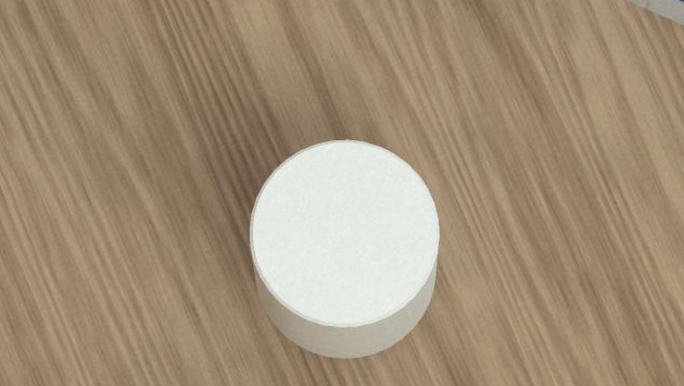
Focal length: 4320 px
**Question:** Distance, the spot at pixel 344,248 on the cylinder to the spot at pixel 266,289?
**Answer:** 2.1 centimeters

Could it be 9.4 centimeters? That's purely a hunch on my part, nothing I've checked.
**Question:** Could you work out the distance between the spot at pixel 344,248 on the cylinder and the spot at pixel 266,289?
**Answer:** 2.1 centimeters

